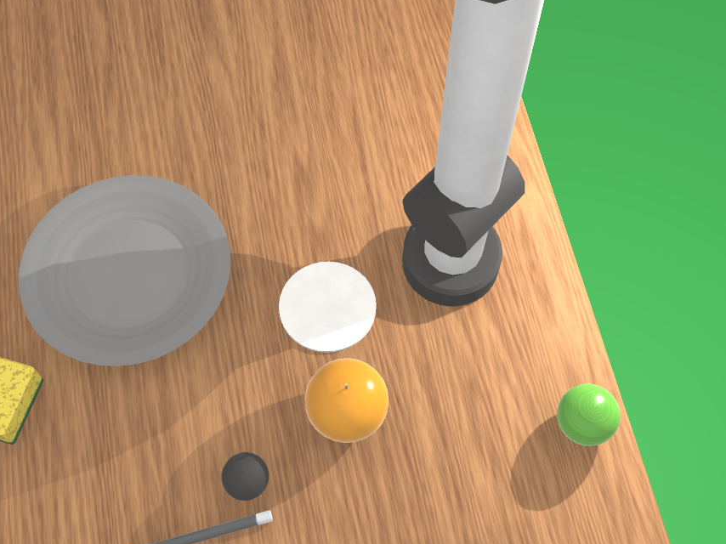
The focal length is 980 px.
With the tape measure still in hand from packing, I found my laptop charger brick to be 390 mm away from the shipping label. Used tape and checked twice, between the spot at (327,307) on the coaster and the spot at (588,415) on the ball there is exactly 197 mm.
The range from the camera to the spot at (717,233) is 1352 mm.
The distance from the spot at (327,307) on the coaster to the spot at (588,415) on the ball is 197 mm.
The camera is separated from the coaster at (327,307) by 707 mm.
